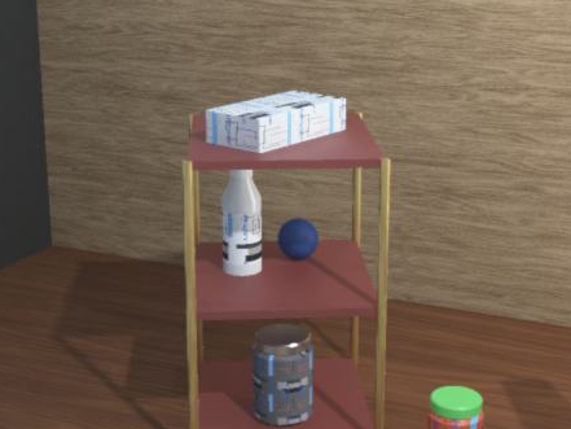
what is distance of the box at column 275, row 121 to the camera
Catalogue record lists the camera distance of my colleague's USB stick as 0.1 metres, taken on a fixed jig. 1.31 metres.
